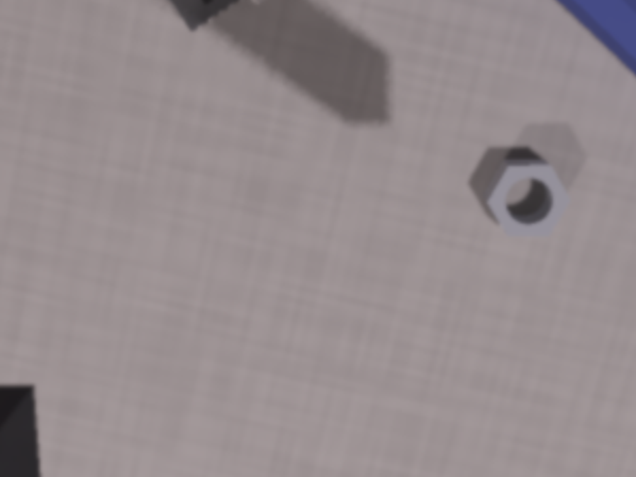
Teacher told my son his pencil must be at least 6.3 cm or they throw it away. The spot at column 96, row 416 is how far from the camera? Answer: roughly 21 cm
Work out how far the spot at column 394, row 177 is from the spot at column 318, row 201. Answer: roughly 1.5 cm
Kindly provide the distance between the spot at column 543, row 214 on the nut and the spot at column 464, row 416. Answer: roughly 4.3 cm
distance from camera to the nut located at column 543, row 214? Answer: roughly 19.4 cm
